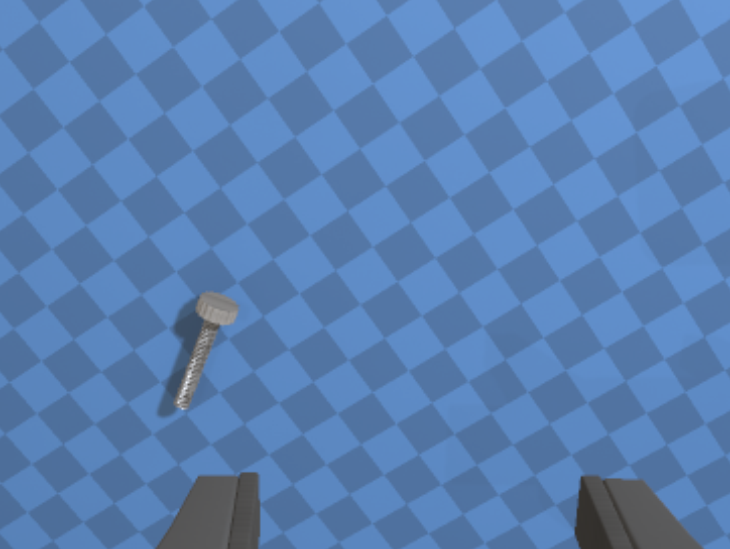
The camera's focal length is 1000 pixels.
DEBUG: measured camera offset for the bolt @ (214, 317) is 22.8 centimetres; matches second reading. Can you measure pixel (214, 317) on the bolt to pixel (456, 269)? It comes to 5.7 centimetres.
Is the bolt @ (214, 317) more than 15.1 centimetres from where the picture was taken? Yes
